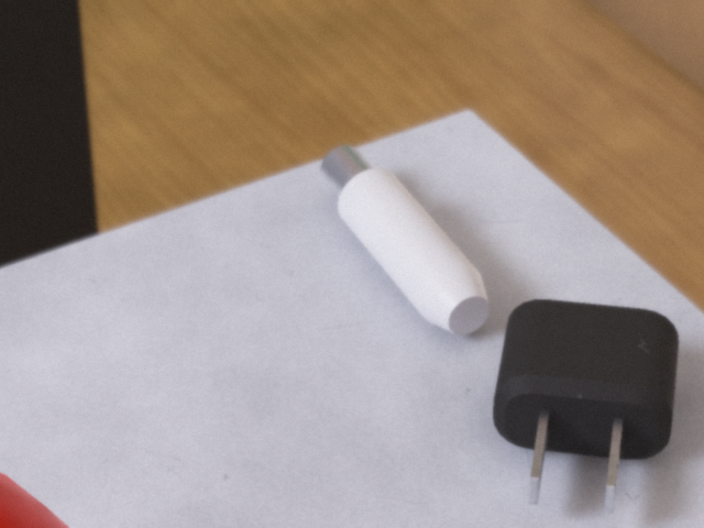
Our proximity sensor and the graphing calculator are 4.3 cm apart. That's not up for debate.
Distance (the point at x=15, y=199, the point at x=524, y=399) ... 38 cm
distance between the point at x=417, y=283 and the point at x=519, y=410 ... 4 cm
